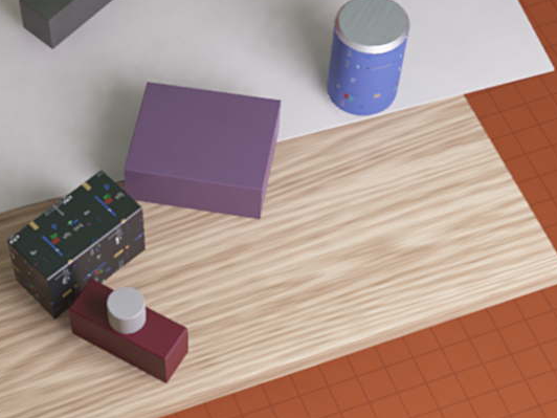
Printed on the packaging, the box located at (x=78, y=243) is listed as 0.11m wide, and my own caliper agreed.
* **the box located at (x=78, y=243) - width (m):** 0.11
